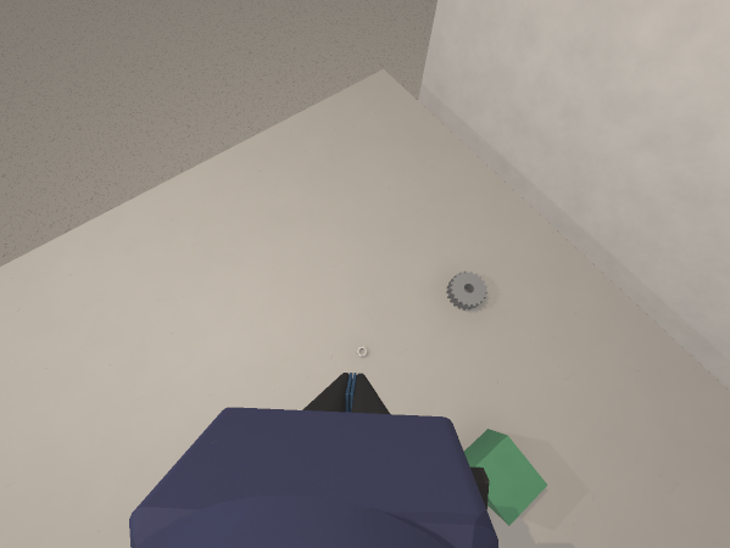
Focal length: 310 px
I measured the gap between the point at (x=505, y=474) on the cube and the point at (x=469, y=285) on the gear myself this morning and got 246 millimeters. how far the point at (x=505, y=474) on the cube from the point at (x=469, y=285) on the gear That's given as 246 millimeters.
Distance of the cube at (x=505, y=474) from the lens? It's 360 millimeters away.
